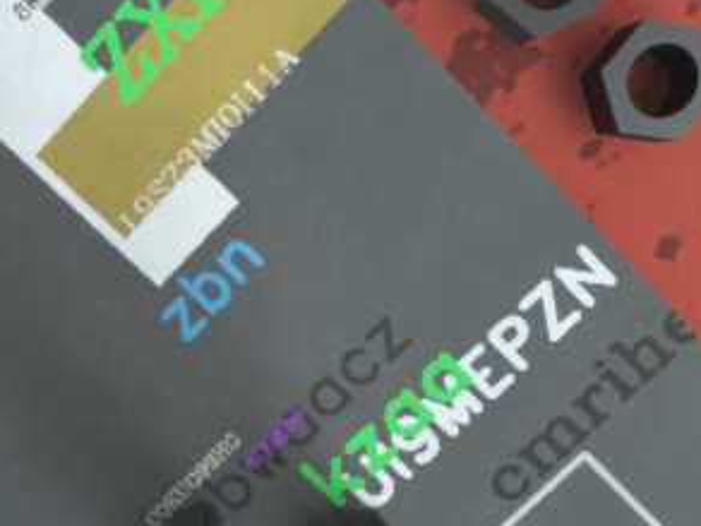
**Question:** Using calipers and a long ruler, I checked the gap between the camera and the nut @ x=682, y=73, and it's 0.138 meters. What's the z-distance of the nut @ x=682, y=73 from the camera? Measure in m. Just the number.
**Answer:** 0.138

